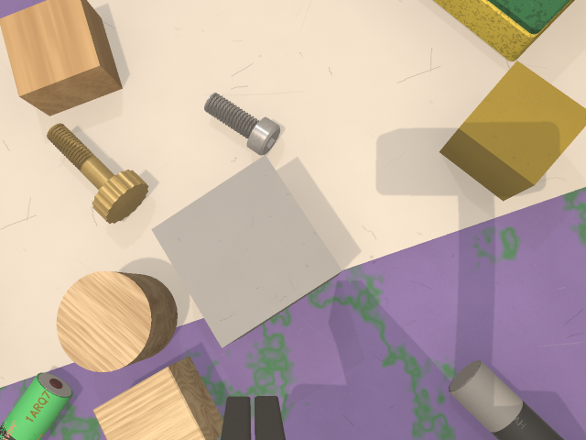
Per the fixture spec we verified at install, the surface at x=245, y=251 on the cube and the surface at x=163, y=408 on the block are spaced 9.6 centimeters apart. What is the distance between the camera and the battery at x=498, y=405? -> 28.3 centimeters
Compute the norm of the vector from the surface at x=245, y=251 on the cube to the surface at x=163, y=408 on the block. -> 9.6 centimeters
